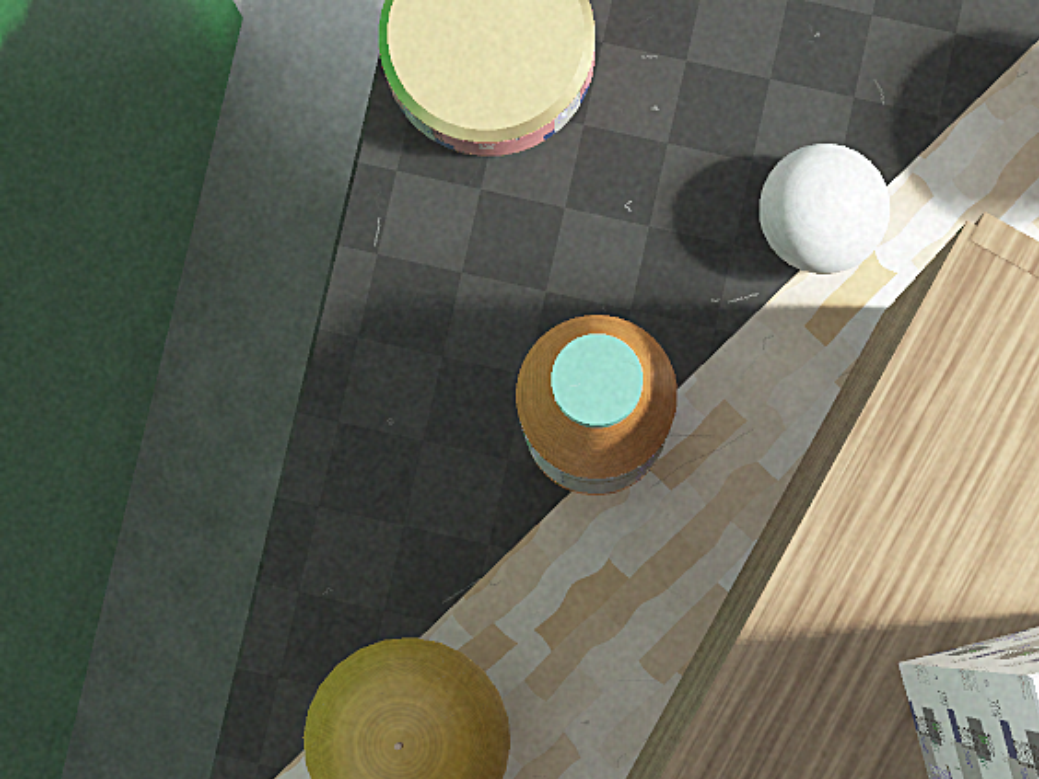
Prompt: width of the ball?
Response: about 50 millimeters

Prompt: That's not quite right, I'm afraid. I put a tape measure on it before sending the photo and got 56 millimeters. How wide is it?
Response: 56 millimeters

